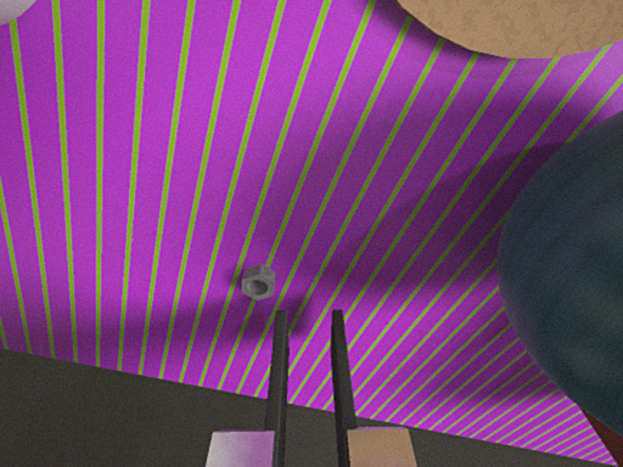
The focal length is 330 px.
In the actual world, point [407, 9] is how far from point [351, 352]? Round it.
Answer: 0.11 m
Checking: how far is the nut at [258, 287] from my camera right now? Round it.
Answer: 0.1 m
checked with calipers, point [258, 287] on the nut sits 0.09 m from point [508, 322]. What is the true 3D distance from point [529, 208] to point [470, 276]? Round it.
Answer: 0.05 m
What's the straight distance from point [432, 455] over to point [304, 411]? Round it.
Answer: 0.18 m
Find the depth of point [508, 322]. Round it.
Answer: 0.12 m
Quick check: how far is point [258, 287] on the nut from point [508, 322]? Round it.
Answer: 0.09 m
